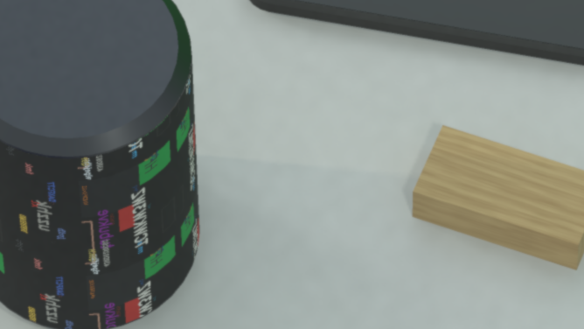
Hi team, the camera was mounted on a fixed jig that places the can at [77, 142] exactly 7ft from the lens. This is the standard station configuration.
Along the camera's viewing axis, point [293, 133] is 8ft out.
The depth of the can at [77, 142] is 7ft.
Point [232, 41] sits 8ft from the camera.
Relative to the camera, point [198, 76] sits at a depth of 8ft.
